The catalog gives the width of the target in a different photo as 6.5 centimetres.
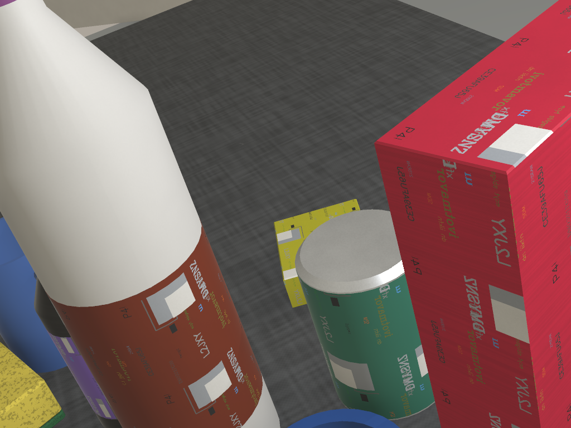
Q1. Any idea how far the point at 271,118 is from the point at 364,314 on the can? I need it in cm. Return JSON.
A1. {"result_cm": 47.3}

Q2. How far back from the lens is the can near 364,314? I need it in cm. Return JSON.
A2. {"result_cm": 41.8}

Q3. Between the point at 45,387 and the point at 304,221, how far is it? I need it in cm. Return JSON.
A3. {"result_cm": 23}

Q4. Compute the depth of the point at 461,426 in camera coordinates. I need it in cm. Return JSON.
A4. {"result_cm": 38.3}

